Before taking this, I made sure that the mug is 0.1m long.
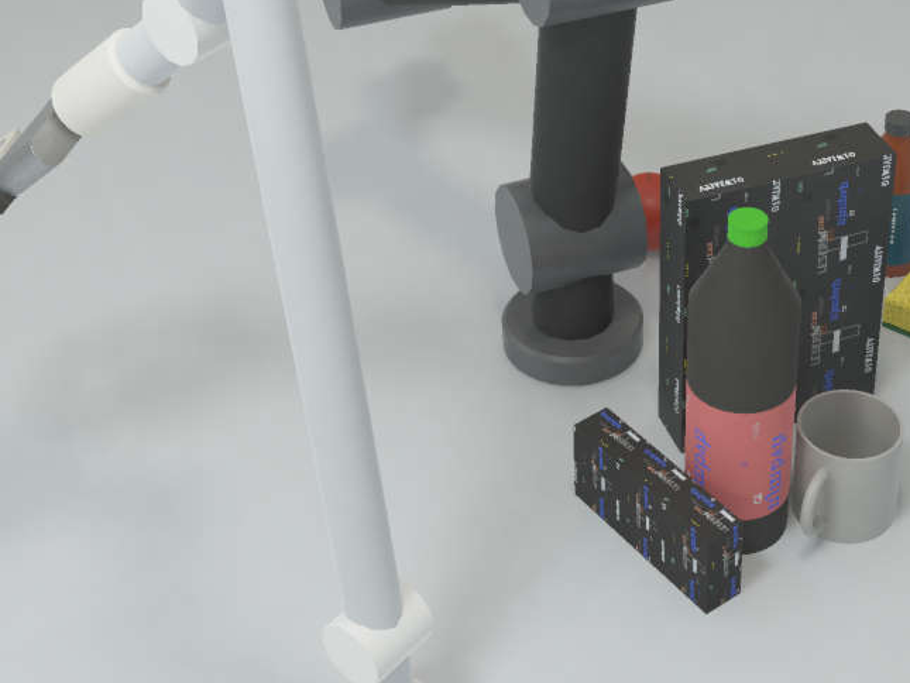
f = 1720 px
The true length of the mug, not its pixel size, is 0.1m.
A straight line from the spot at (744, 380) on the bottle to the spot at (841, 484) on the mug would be 0.12m long.
